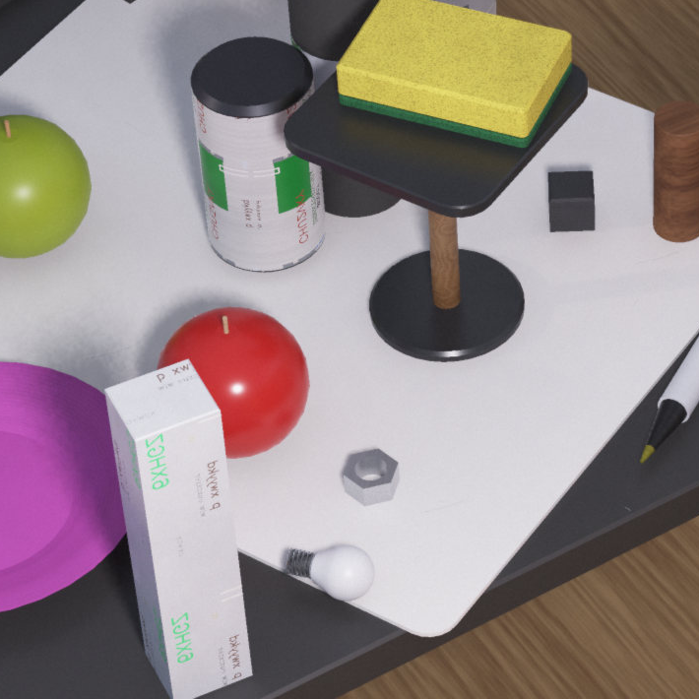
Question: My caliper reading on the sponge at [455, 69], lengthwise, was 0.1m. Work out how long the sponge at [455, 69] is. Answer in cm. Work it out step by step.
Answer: Physical span ≈ 10.0 cm (given)
No estimate is needed, so the answer is 10.0 cm.
